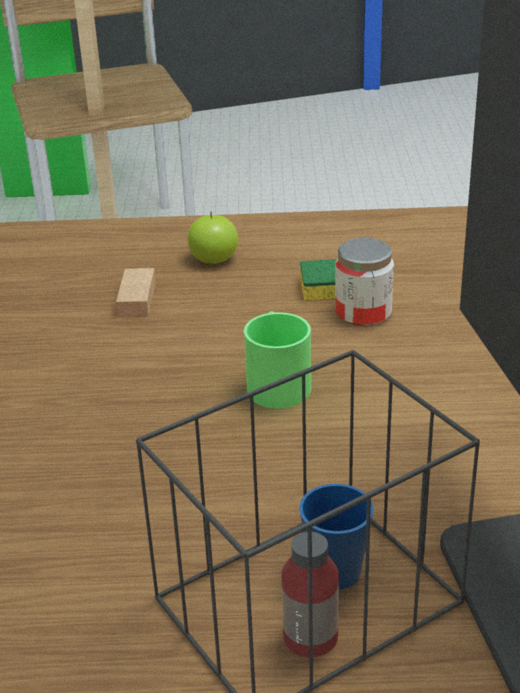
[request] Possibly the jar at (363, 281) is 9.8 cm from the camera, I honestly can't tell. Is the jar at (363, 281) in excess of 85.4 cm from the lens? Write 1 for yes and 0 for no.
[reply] 1
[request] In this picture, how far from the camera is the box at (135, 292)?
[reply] 140.4 cm
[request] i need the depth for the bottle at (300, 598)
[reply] 87.7 cm
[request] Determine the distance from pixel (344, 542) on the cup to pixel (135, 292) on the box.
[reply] 58 cm
